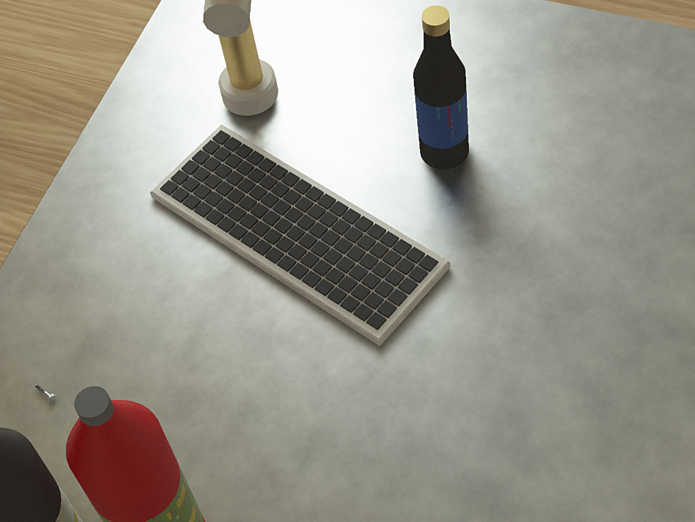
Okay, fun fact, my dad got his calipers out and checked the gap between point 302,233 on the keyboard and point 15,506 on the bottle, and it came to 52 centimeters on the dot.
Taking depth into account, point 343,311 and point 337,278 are 4.2 centimeters apart.
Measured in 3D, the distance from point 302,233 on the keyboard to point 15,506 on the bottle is 52 centimeters.
